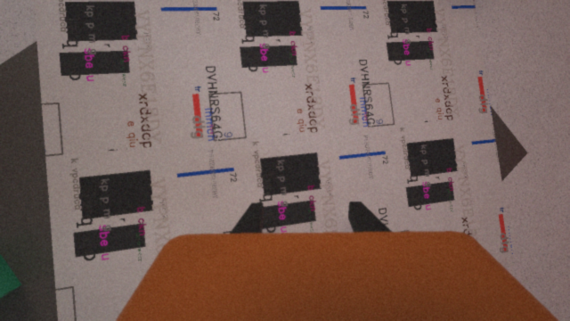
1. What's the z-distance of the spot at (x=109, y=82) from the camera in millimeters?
161
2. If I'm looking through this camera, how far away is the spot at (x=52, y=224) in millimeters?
151
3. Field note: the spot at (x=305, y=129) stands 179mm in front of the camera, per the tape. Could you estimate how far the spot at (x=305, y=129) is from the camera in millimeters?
179
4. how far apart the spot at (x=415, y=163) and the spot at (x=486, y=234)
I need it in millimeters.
75
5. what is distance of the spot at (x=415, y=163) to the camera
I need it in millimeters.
191
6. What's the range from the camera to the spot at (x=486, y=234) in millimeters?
197
